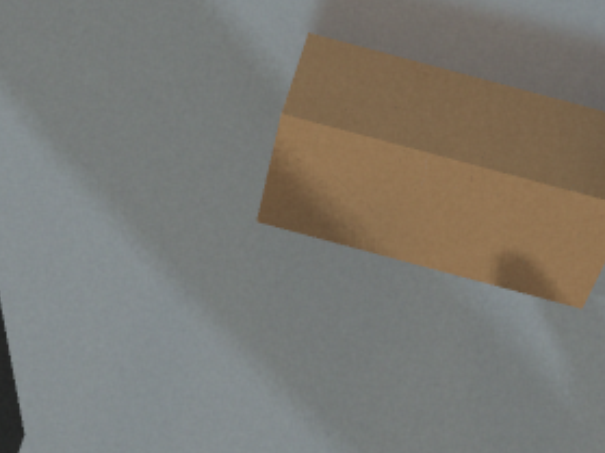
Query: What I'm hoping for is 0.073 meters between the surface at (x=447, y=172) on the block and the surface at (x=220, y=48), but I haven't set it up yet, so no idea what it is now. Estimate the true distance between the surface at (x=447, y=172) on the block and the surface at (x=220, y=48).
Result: about 0.098 meters
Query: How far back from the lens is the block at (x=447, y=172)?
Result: about 0.36 meters
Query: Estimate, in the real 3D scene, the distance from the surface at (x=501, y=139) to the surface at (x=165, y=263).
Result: about 0.166 meters
